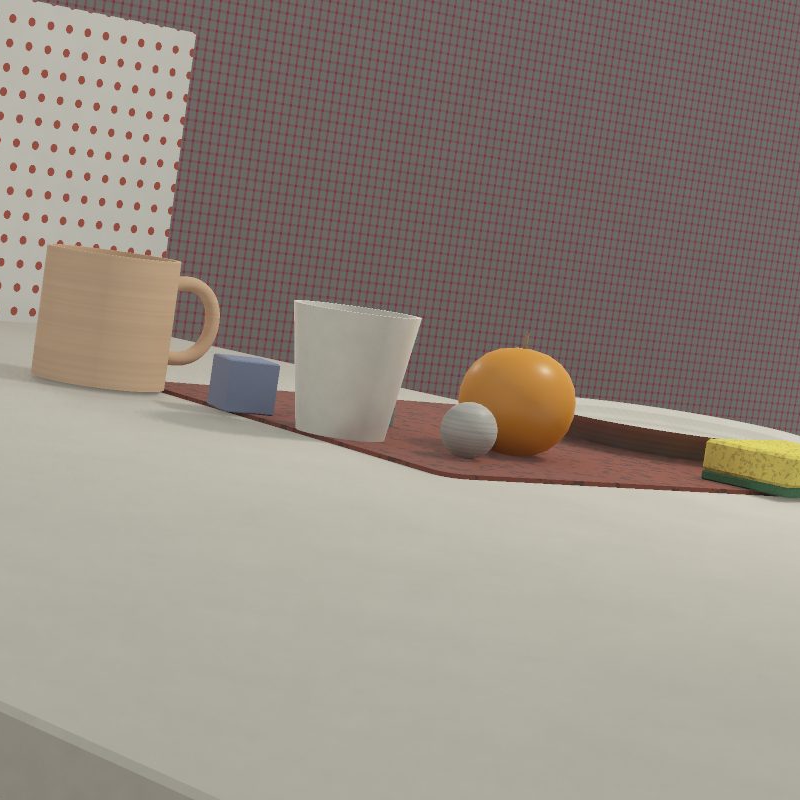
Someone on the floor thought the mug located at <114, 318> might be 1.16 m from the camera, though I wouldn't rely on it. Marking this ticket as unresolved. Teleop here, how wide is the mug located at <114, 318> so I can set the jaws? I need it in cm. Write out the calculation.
Distance from the camera ≈ 142.3 cm
Edge pixels: (119, 389), (137, 254)
Size in the image = √((137 - 119)² + (389 - 254)²) = 136 px
Focal length ≈ 2170 px
True size = distance from the camera · size in the image / focal length = 142.3 · 136 / 2170 = 8.9 cm
